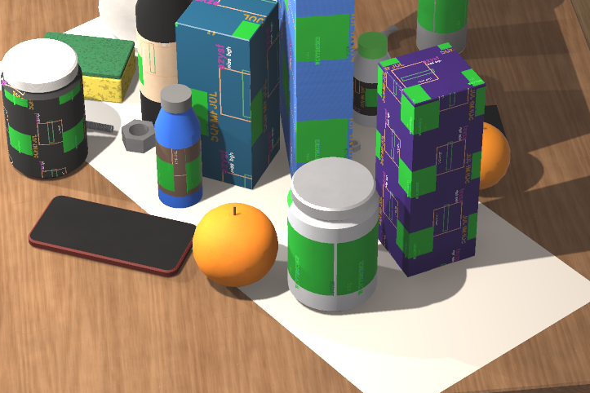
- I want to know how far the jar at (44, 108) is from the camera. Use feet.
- 7.1 feet
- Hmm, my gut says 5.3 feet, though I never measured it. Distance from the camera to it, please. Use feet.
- 7.1 feet
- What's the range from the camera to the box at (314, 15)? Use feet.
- 6.7 feet
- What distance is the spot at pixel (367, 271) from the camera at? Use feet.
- 6.7 feet
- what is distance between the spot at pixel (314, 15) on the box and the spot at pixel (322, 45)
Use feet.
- 0.1 feet
